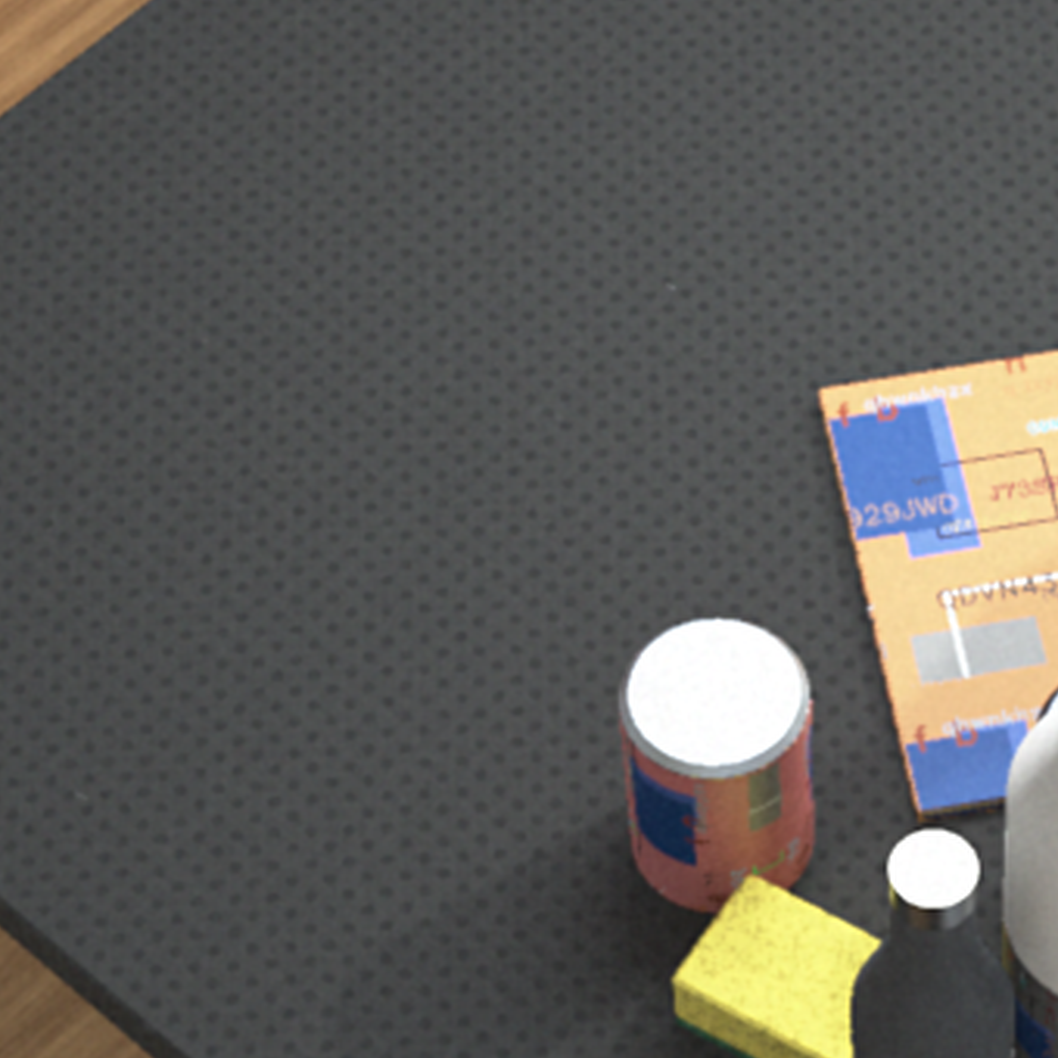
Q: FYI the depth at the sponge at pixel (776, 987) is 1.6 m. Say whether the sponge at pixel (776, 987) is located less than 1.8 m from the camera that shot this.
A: Yes
